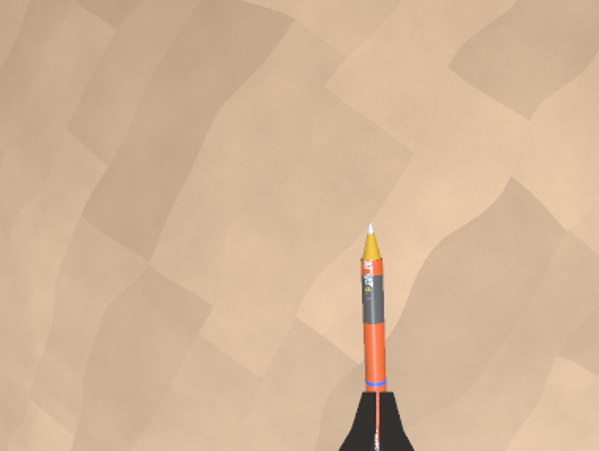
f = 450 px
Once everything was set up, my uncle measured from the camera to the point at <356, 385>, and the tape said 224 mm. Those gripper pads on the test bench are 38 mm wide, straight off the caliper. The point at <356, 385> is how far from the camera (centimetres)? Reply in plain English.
That's 22.4 centimetres.
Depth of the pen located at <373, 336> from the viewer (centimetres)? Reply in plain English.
20.9 centimetres.
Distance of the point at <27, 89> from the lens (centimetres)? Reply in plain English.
The depth is 25.3 centimetres.
